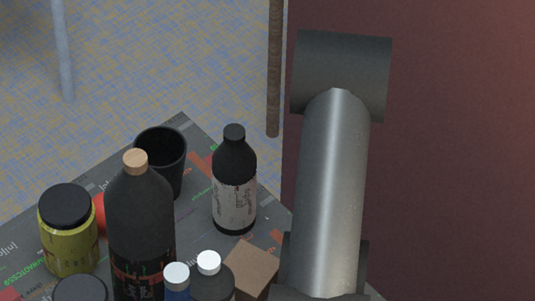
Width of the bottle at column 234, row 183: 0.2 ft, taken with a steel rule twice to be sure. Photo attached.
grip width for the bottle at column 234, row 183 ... 0.2 ft
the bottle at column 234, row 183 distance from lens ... 7 ft
